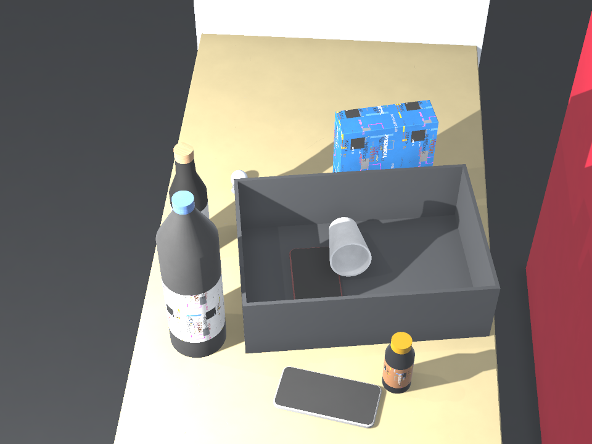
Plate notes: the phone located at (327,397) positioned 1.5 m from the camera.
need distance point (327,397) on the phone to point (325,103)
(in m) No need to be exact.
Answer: 0.6 m.
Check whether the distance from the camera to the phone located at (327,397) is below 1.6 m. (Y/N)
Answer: Y.
